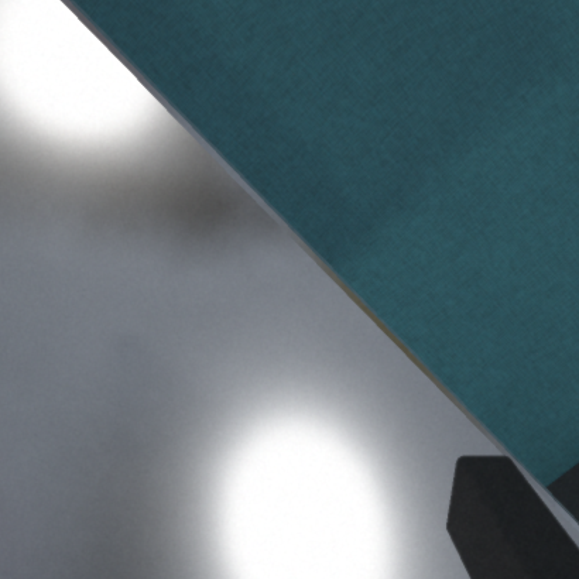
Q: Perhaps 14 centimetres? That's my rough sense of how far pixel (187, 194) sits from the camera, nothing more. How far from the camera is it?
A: 18.6 centimetres.
